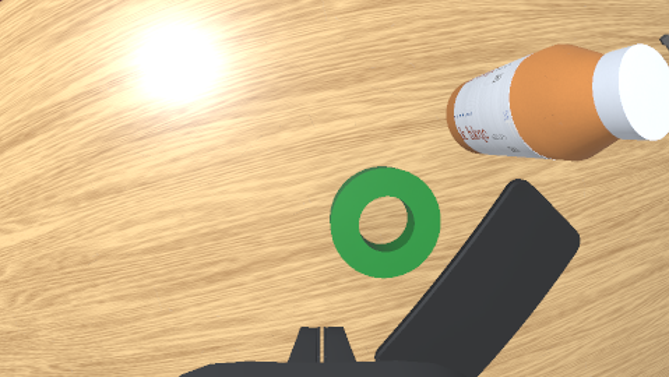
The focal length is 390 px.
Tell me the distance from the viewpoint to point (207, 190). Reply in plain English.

The depth is 229 mm.

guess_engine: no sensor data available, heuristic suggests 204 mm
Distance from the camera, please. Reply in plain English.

Its depth is about 229 mm.

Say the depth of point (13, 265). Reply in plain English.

Its depth is about 229 mm.

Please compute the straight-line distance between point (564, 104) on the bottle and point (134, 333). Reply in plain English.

Looks like 286 mm.

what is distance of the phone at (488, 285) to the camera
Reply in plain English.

About 234 mm from the camera.

